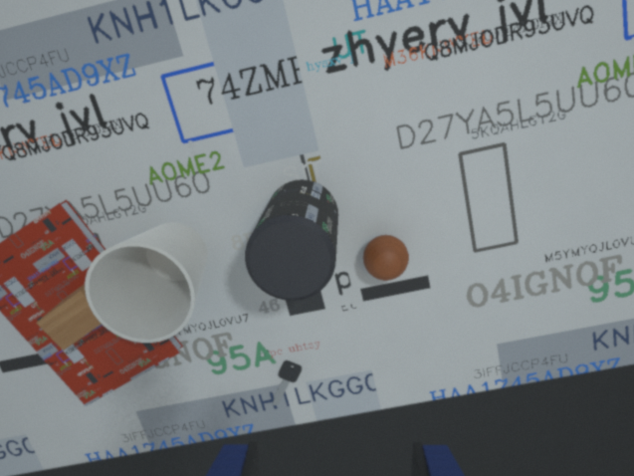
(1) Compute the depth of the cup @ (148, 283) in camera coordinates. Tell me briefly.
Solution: Its depth is about 50 centimetres.
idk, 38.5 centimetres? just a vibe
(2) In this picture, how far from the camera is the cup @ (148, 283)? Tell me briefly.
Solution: Around 50 centimetres.
